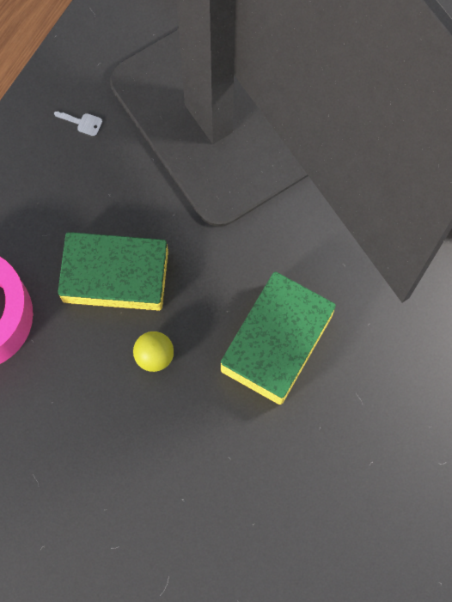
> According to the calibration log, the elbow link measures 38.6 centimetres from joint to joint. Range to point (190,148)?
The distance between the lens and point (190,148) is 108.7 centimetres.
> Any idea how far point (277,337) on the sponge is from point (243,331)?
Taking depth into account, point (277,337) on the sponge and point (243,331) are 3.3 centimetres apart.
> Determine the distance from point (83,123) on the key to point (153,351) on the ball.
The vector from point (83,123) on the key to point (153,351) on the ball has a length of 27.5 centimetres.
